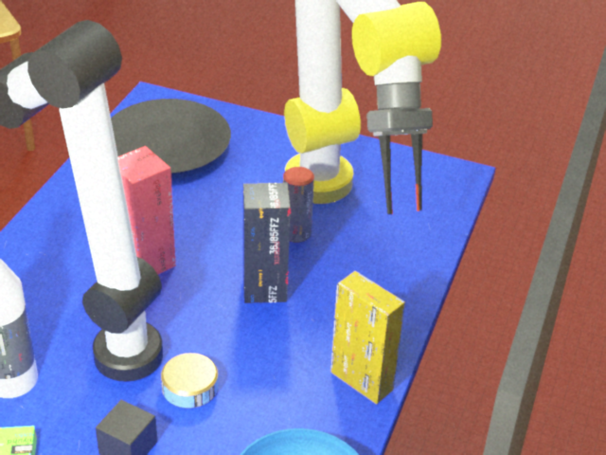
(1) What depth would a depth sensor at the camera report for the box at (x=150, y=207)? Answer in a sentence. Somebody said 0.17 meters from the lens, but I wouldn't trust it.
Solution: I'd estimate 1.72 meters.
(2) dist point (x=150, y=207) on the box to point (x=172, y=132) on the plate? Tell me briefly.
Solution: ~0.44 meters
